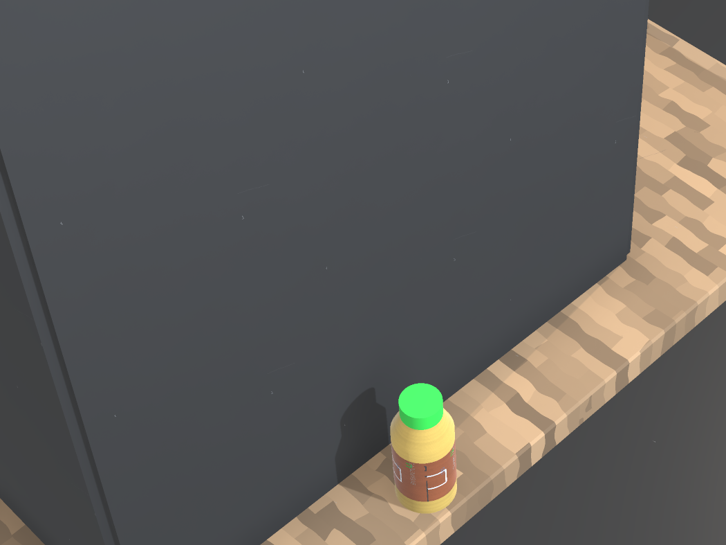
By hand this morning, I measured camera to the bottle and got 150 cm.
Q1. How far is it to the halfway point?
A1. 75 cm

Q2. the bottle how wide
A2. 5.5 cm

